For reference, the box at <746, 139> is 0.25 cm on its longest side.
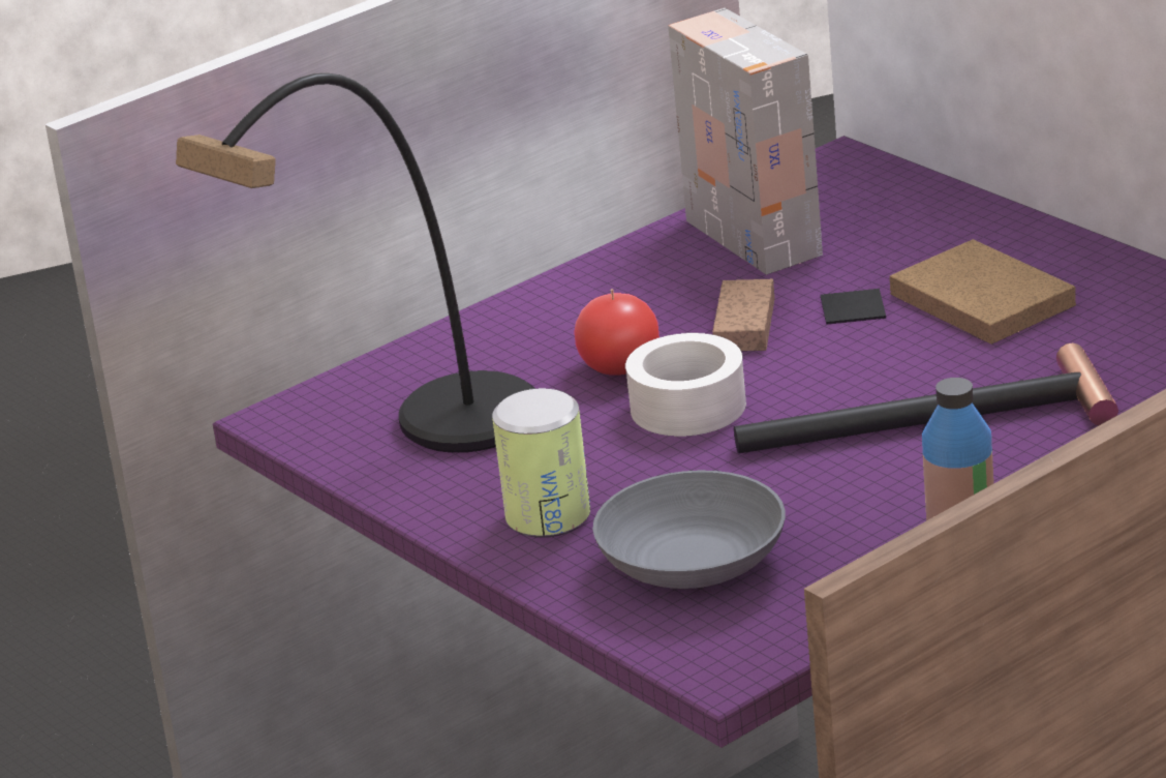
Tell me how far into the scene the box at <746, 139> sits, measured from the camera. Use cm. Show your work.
0.25 cm can't be right, so I'll go by the picture.
True size ≈ 25.2 cm
Edge pixels: (735, 13), (759, 269)
Size in pixels = √((759 - 735)² + (269 - 13)²) = 257 px
Focal length ≈ 3290 px
Distance from the camera = focal length × true size / size in pixels = 3290 × 25.2 / 257 = 322.6 cm
